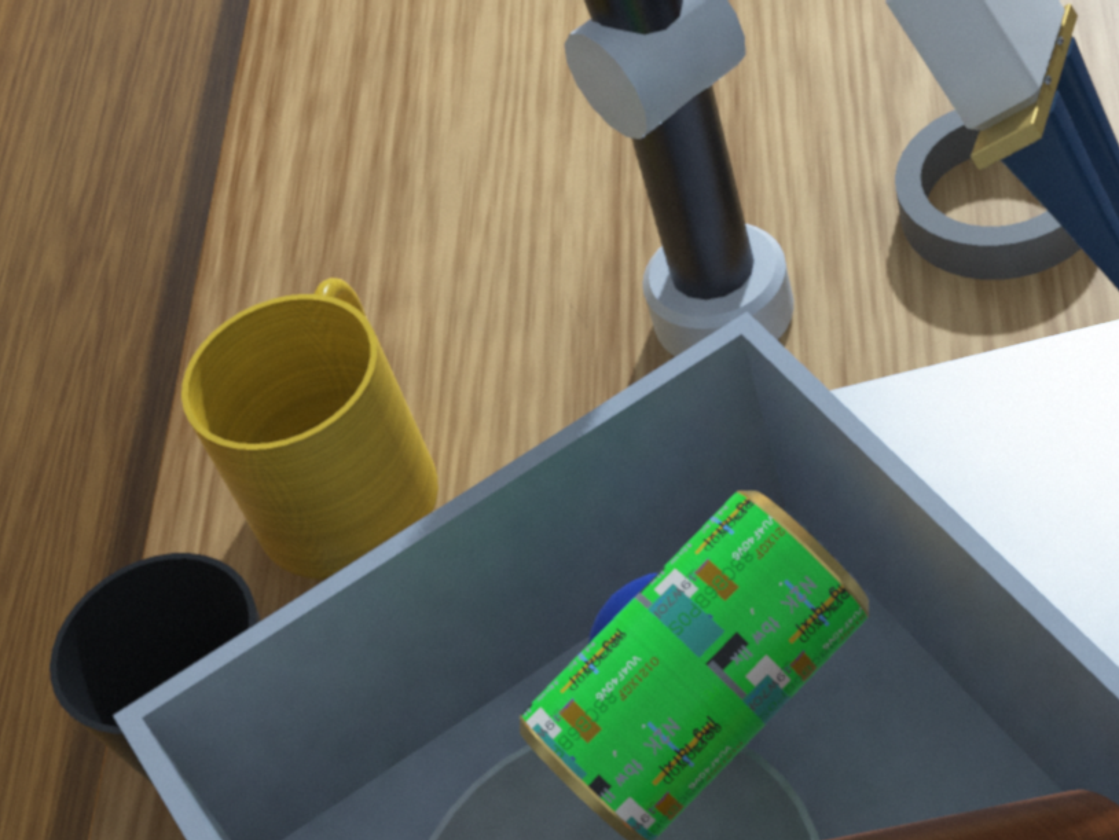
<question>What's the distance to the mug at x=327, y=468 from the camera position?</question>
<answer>Approximately 94.7 centimetres</answer>
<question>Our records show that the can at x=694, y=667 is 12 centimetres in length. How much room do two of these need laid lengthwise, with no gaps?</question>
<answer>24 centimetres</answer>
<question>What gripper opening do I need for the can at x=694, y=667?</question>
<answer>Approximately 6.4 centimetres</answer>
